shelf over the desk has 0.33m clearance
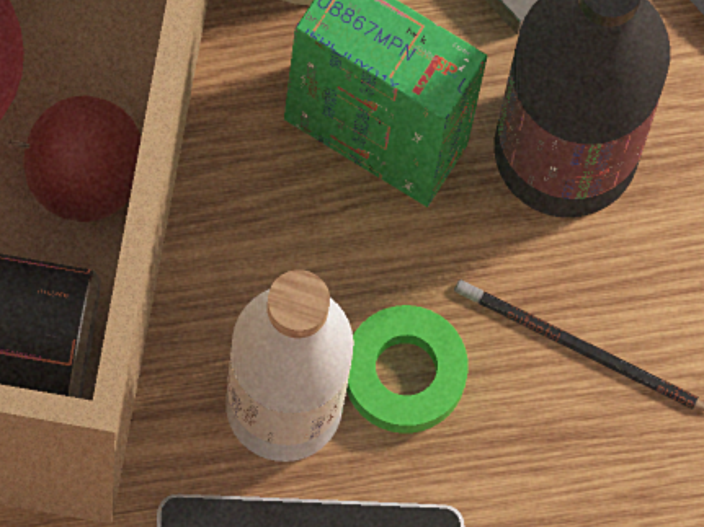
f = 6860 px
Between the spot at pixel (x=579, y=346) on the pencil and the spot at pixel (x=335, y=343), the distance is 0.21m.
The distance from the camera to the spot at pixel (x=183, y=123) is 3.53m.
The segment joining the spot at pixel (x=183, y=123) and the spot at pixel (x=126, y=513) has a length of 0.2m.
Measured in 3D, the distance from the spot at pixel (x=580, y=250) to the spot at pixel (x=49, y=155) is 0.28m.
